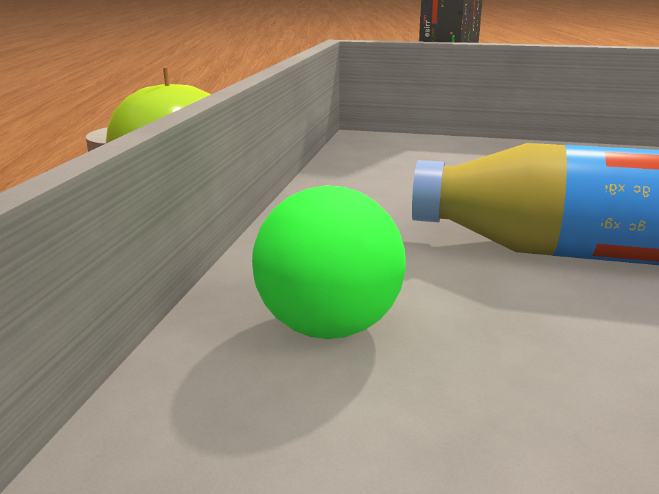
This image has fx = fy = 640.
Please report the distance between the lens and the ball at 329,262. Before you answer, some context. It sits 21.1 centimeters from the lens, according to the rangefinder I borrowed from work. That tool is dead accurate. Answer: 21.1 centimeters
